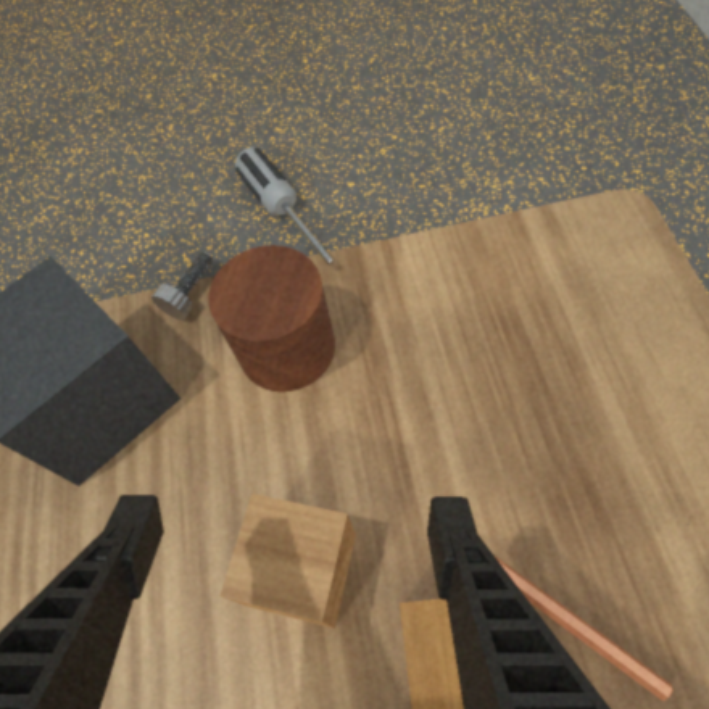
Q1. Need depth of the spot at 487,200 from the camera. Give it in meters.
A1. 0.318 metres

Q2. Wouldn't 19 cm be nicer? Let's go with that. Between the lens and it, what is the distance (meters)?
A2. 0.318 metres

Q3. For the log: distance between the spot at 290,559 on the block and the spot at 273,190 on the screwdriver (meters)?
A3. 0.193 metres

